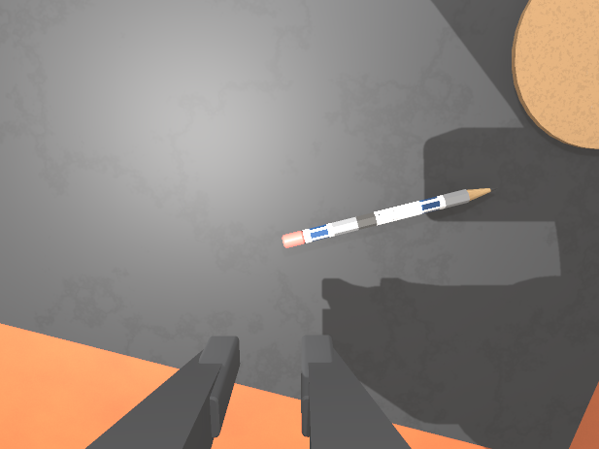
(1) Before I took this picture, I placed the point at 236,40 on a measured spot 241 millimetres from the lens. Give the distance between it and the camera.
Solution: 241 millimetres
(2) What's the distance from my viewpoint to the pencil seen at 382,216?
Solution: around 250 millimetres
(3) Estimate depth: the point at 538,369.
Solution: around 275 millimetres
